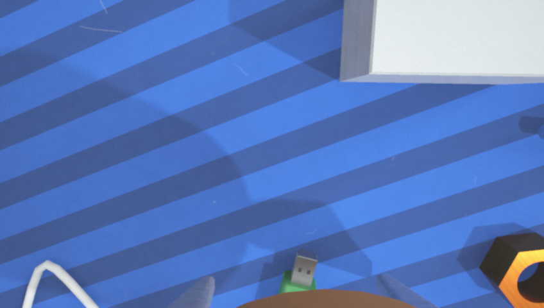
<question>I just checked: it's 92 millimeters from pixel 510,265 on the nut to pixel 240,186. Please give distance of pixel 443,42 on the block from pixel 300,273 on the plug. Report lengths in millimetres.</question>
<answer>84 millimeters</answer>
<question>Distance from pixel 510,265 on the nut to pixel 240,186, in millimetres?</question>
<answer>92 millimeters</answer>
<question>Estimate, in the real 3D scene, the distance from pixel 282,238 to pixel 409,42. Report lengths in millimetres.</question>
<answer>81 millimeters</answer>
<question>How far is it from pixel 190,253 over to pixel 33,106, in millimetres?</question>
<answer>78 millimeters</answer>
